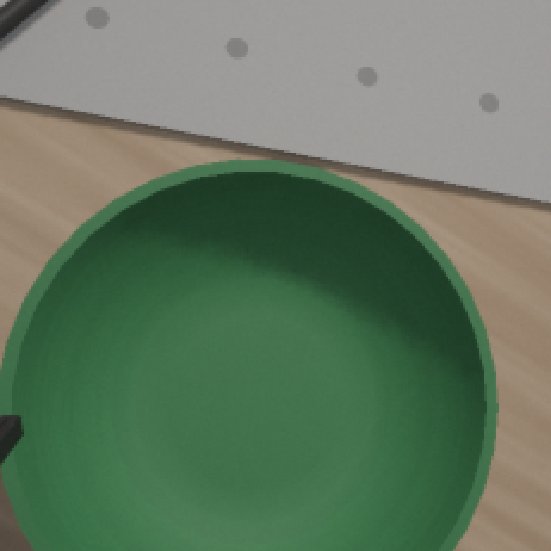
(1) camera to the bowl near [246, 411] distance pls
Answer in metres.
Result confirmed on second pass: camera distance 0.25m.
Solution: 0.25m
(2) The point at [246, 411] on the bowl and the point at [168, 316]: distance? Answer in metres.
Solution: 0.042m
